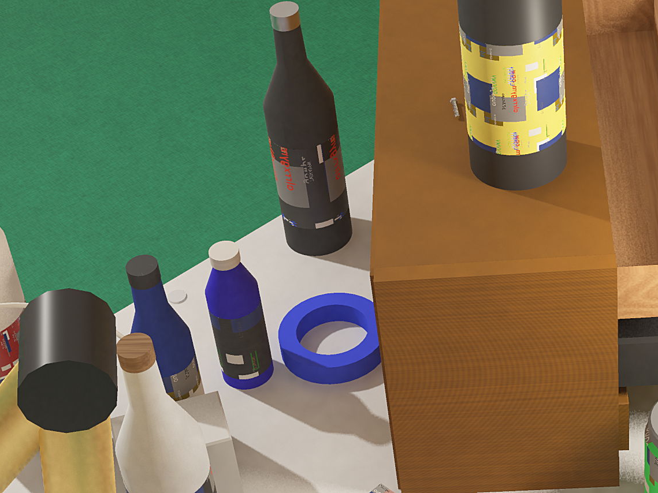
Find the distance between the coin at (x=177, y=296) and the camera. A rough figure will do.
6 ft, roughly.

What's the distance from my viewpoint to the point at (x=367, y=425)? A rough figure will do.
It's about 6 ft away.

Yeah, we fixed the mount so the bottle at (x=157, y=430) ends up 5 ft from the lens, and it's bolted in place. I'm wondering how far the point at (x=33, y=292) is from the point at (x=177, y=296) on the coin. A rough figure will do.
It comes to 5 ft.

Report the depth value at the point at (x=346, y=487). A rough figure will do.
Depth: 6 ft.

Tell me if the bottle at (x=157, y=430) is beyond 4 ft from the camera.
Yes.

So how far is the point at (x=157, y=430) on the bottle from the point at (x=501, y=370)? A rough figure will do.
It comes to 1 ft.

